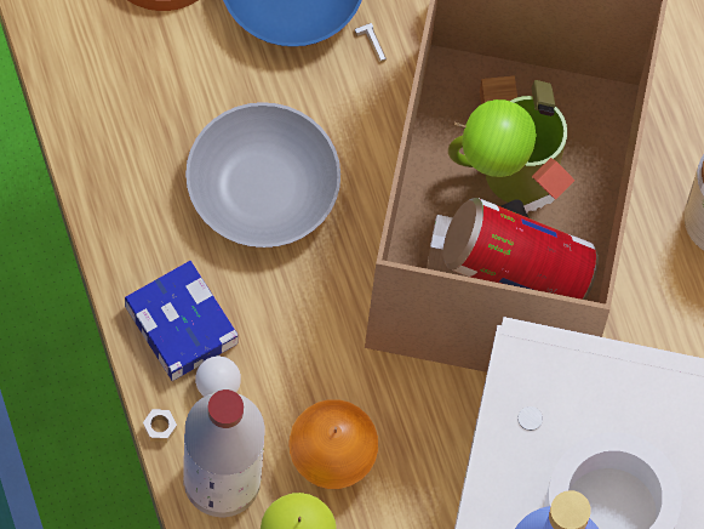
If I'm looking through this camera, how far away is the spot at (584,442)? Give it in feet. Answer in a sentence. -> The camera sees the spot at (584,442) at a depth of 12.2 ft.
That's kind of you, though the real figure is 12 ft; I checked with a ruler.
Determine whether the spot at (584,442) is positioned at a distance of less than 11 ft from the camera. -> nope
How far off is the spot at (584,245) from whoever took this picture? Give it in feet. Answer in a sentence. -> The camera is separated from the spot at (584,245) by 12.9 ft.
